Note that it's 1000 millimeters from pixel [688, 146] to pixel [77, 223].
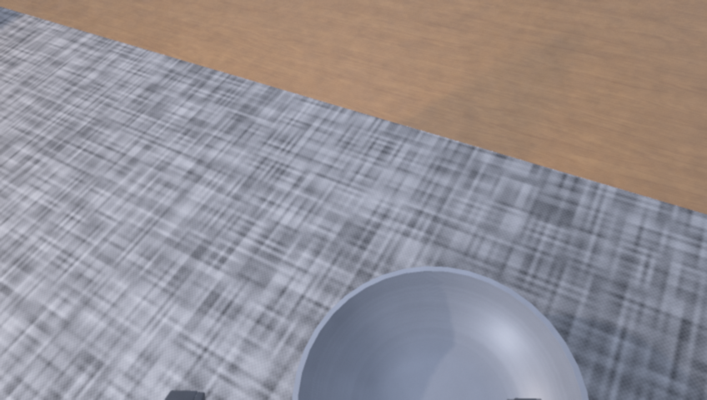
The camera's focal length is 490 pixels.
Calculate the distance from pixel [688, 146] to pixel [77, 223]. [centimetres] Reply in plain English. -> Straight line: 100 cm.
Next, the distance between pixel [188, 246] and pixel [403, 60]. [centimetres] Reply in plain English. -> I get 99 cm.
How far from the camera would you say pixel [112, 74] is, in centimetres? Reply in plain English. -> 36.8 cm.
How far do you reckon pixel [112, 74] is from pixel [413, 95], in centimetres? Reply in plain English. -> I get 79.2 cm.
